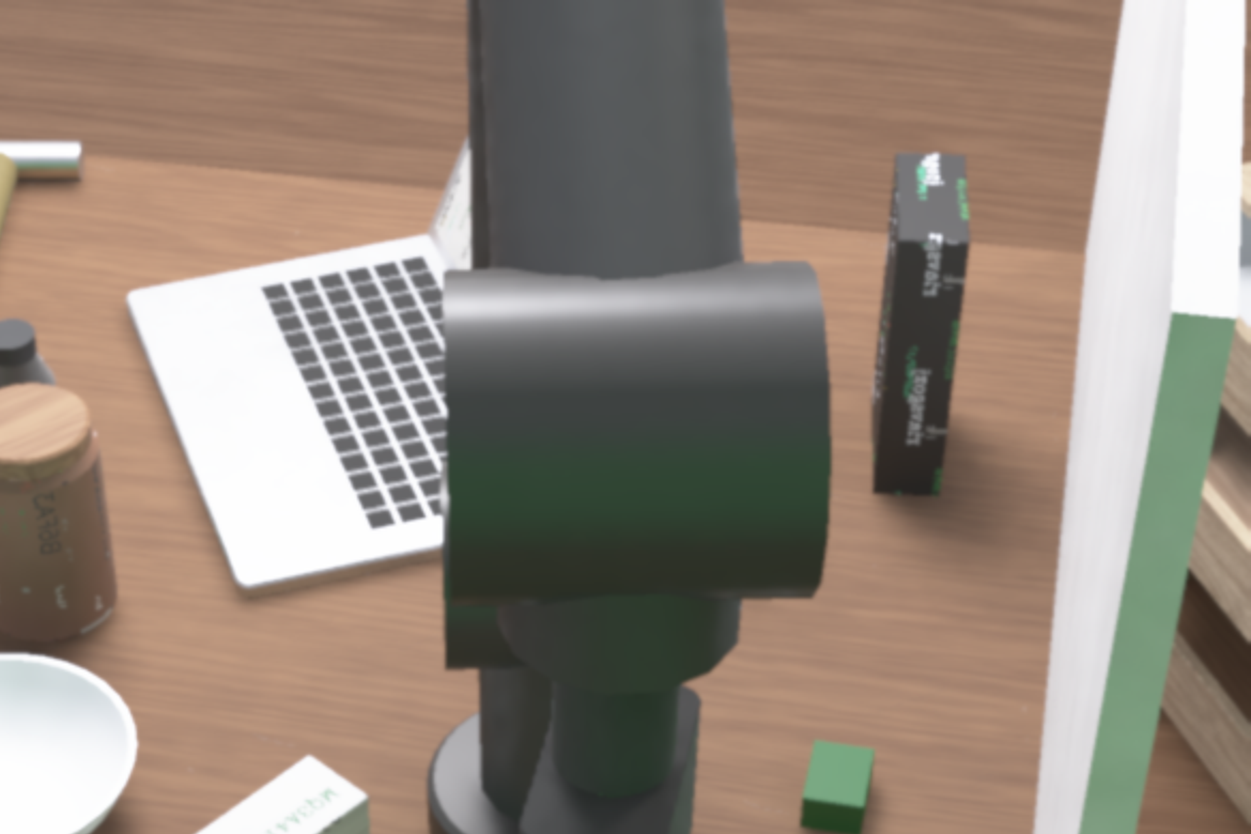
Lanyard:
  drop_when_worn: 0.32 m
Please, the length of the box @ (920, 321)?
About 0.2 m, I think.

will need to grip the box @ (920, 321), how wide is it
Approximately 0.04 m.

